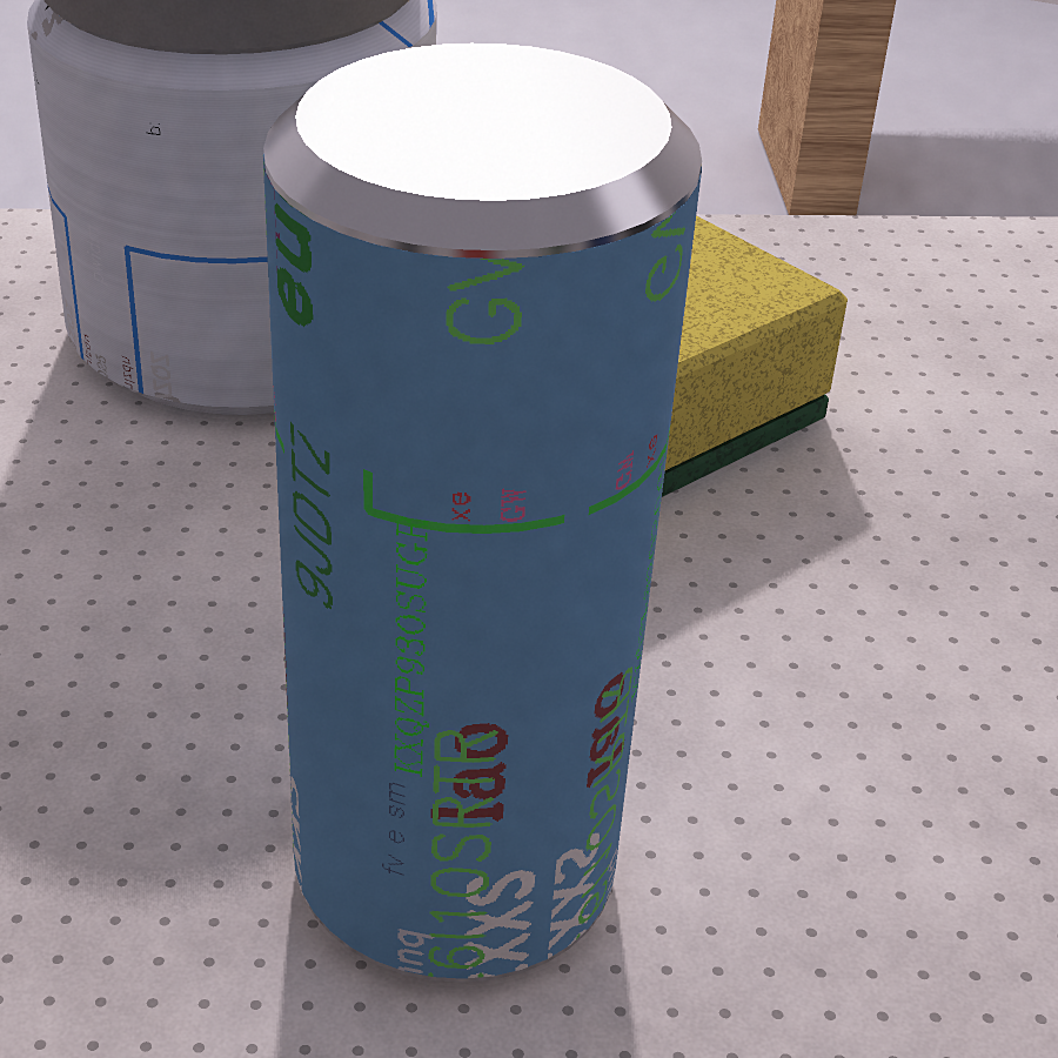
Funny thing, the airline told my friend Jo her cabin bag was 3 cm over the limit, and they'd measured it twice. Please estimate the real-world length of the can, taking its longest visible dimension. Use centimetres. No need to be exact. roughly 14 cm
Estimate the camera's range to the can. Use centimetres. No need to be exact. roughly 21 cm
